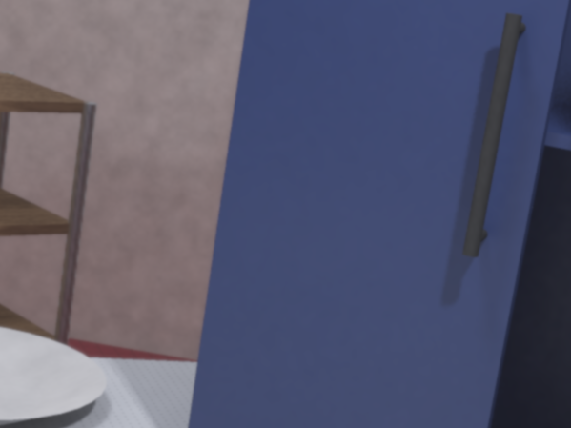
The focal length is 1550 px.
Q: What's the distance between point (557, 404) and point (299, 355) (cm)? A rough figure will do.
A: I get 29 centimeters.
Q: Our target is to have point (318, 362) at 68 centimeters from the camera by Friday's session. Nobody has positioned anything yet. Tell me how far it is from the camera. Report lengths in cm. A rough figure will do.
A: About 115 centimeters from the camera.
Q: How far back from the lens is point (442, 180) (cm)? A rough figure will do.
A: Point (442, 180) sits about 110 centimeters away.
